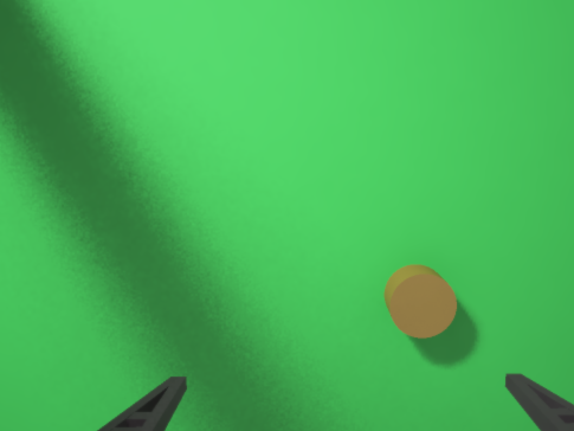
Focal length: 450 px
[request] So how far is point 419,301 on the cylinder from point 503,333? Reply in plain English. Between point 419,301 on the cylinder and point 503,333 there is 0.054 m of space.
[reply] That's given as 0.054 m.
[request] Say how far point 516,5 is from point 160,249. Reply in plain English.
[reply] 0.195 m
